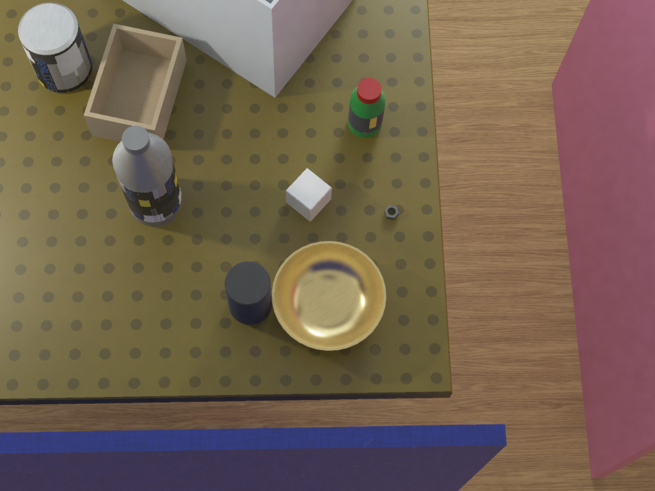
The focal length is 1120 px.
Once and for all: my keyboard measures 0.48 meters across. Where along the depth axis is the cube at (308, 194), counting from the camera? 1.39 meters
